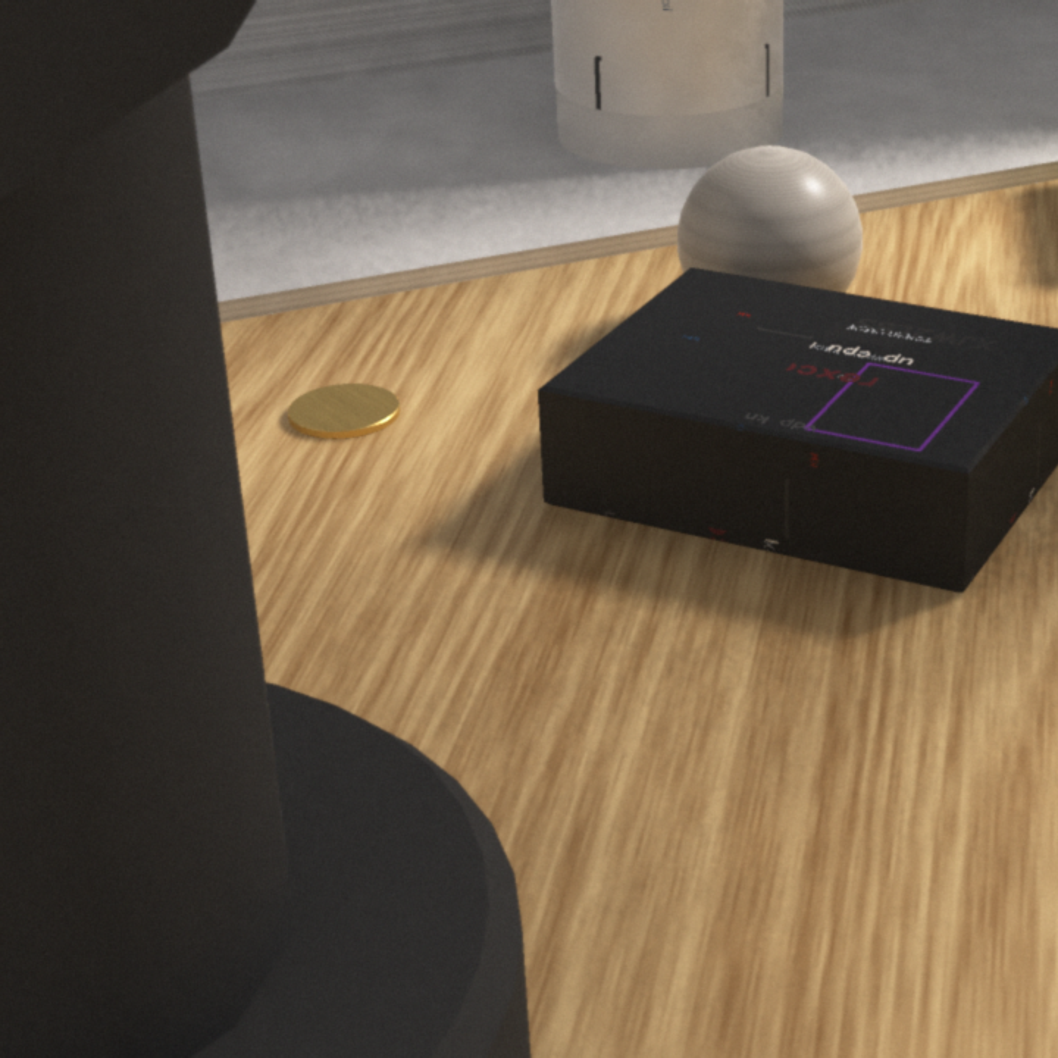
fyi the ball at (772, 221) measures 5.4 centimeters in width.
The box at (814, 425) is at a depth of 58.6 centimeters.
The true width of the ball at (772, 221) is 5.4 centimeters.
